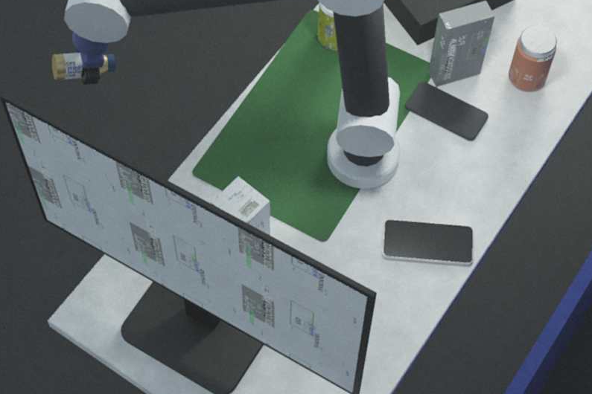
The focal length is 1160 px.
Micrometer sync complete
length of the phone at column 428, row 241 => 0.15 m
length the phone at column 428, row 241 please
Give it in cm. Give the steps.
Physical size = 15.0 cm, as given
So the length is 15.0 cm.
